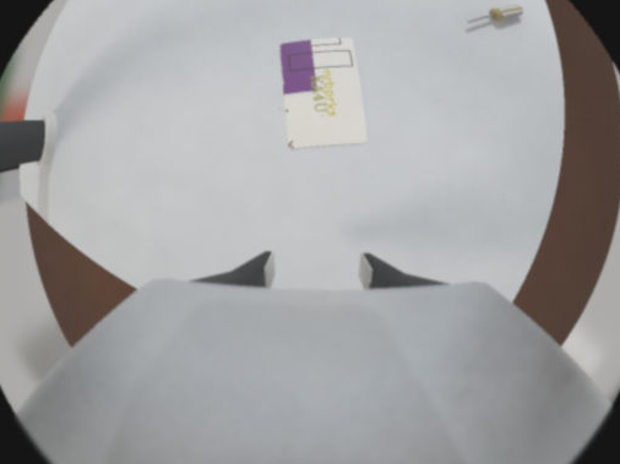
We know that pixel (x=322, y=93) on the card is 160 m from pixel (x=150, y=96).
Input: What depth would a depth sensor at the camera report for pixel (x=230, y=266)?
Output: Roughly 169 millimeters.
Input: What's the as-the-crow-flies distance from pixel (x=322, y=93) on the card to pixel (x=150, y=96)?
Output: About 155 millimeters, going by the photo. Is 160 m a typo?
